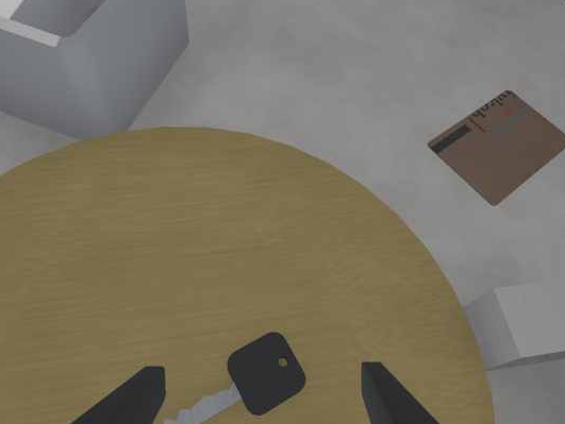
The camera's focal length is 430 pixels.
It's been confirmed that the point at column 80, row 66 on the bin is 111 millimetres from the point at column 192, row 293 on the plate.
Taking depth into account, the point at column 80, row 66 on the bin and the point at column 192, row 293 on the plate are 111 millimetres apart.
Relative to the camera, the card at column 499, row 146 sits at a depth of 264 millimetres.
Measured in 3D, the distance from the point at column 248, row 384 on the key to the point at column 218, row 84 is 177 millimetres.
